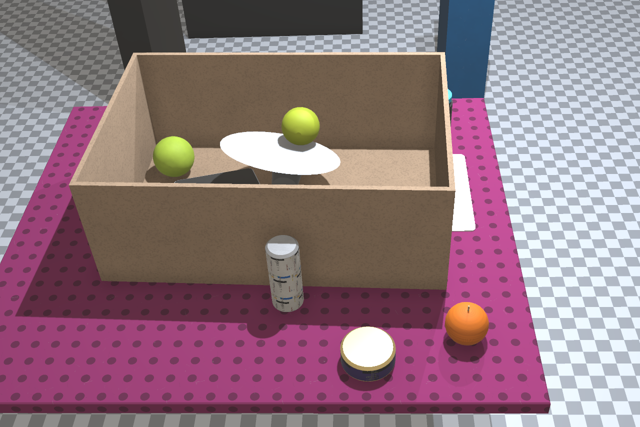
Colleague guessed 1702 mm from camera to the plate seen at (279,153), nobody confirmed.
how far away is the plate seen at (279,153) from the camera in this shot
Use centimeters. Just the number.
146.8
